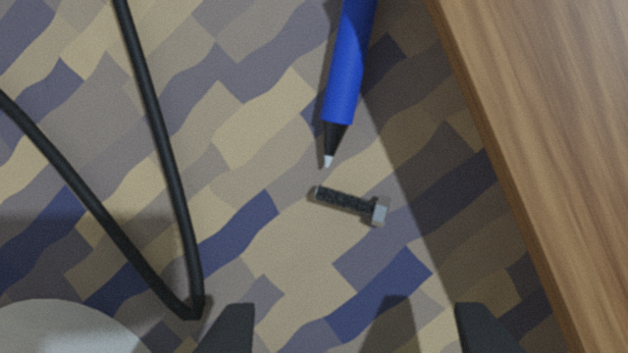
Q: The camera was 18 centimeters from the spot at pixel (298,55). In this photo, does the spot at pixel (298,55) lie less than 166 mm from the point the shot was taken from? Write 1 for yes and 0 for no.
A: 0
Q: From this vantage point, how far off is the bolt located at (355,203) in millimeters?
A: approx. 177 mm
